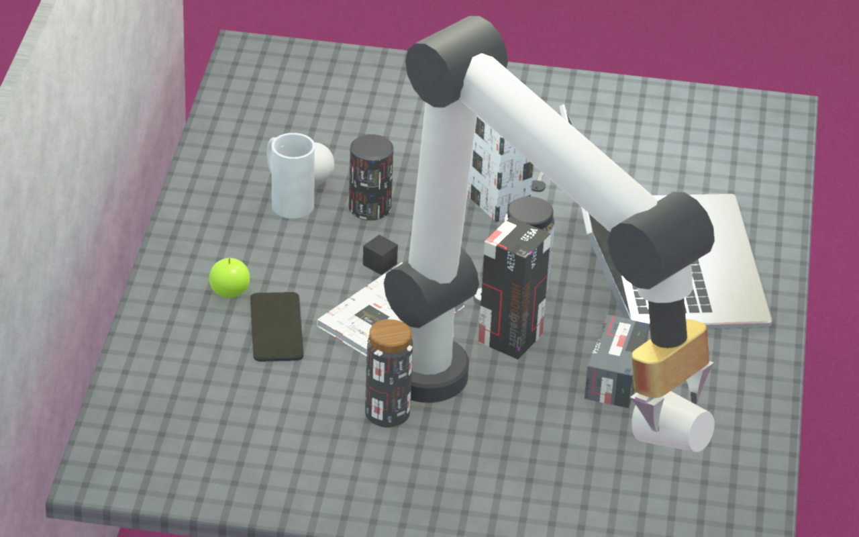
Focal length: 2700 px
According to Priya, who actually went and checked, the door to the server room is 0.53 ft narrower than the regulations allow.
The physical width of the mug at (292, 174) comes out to 0.2 ft.
